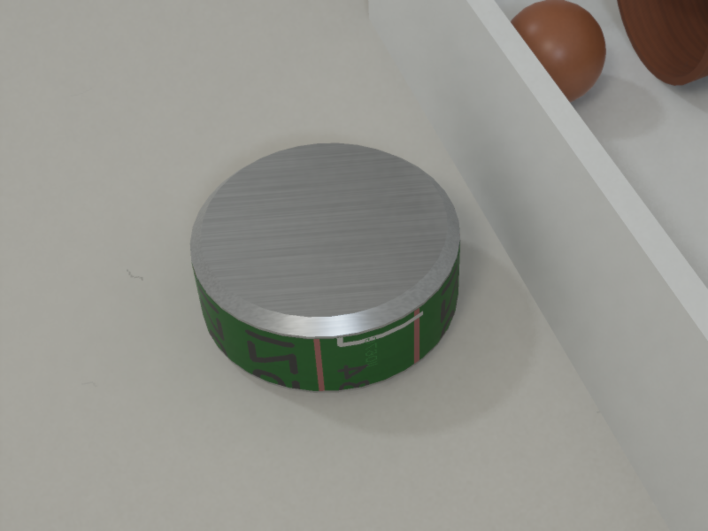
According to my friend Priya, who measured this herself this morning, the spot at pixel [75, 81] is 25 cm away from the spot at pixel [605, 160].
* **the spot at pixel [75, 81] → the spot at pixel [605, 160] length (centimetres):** 25
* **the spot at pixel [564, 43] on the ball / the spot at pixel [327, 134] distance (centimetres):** 10
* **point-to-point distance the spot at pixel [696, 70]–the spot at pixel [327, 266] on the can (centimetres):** 17
